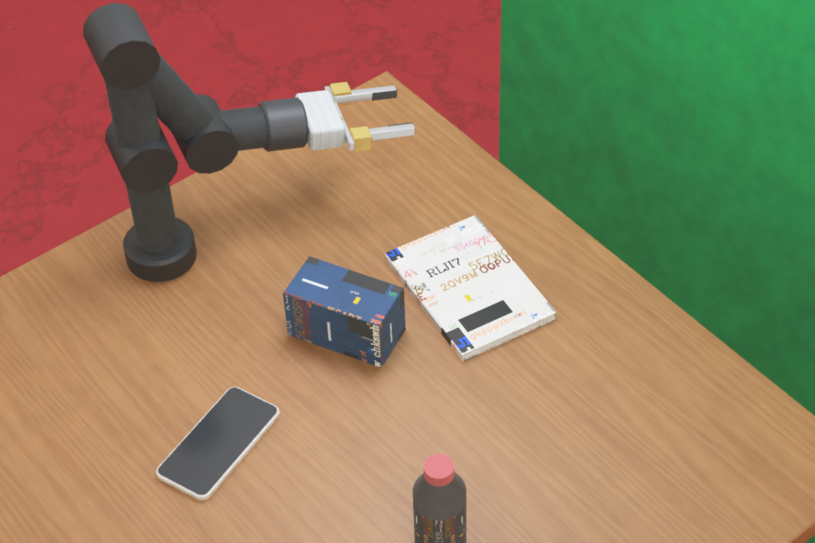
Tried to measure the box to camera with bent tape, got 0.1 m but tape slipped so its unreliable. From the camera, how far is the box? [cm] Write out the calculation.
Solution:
Real span ≈ 9.4 cm
Edge pixels: (331, 350), (357, 272)
Apparent span = √((357 − 331)² + (350 − 272)²) = 82 px
Focal length ≈ 1690 px
Depth = focal length × real span ÷ apparent span = 1690 × 9.4 ÷ 82 = 193.7 cm
